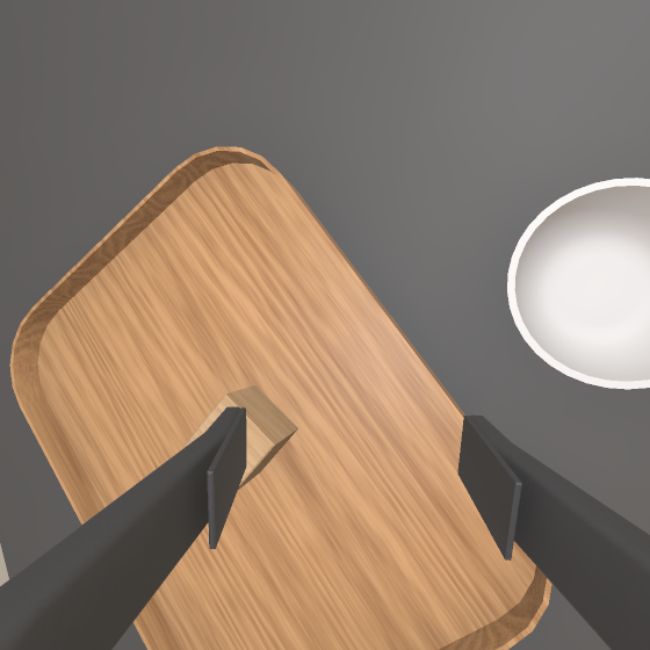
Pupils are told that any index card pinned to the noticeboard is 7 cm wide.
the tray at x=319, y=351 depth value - 21 cm.
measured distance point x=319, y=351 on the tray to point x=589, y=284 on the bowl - 13 cm.
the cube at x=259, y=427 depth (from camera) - 19 cm.
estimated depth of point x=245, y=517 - 22 cm.
